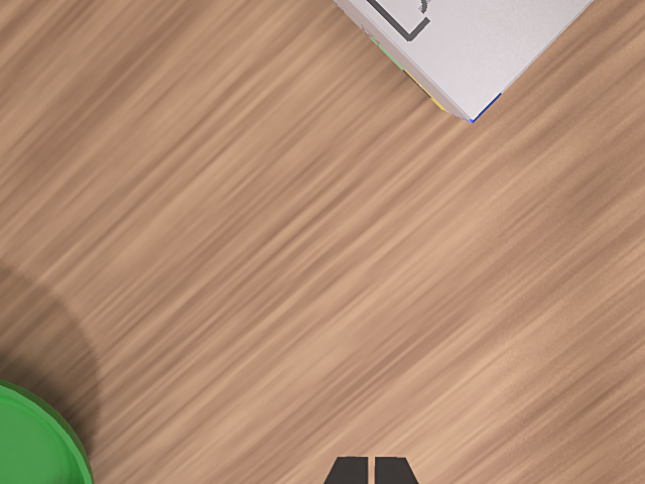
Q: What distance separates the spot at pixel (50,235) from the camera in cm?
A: 31.8 cm
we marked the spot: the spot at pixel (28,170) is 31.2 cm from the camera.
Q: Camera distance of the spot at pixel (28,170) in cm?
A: 31.2 cm
